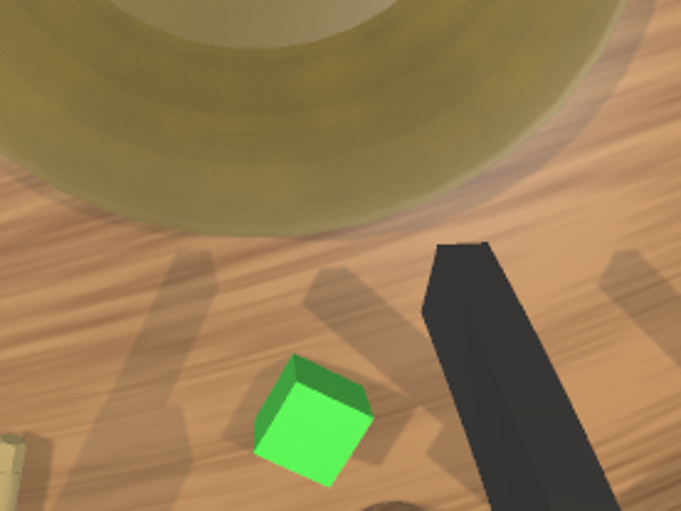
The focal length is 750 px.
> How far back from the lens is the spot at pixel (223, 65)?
Around 194 mm
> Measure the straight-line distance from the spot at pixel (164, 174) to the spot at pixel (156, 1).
Around 49 mm
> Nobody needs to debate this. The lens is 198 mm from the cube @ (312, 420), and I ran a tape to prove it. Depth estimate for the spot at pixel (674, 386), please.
Around 235 mm
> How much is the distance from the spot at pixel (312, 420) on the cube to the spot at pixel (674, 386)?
Around 125 mm
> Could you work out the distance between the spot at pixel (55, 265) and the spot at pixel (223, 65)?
Around 76 mm
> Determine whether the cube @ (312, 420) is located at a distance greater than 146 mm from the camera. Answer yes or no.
Yes
